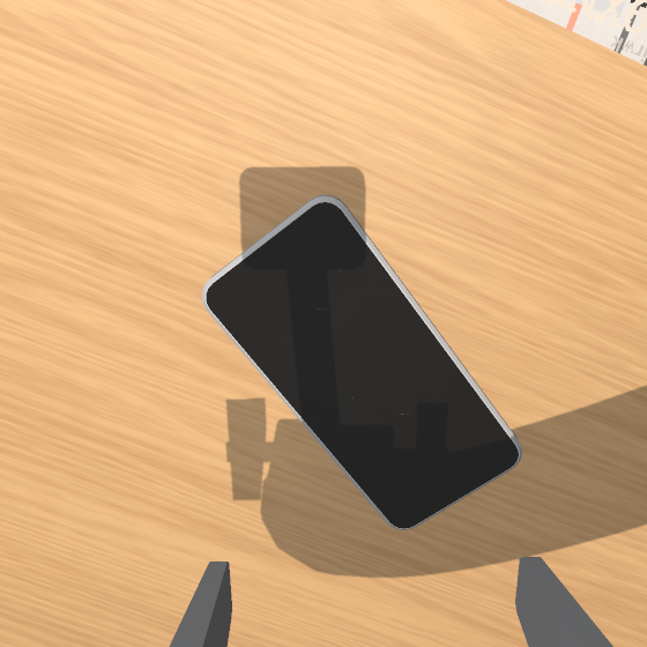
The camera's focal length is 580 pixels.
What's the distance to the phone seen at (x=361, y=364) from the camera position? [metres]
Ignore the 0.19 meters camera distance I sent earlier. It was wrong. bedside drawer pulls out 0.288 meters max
roughly 0.233 meters

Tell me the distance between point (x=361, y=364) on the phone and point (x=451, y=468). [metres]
roughly 0.061 meters

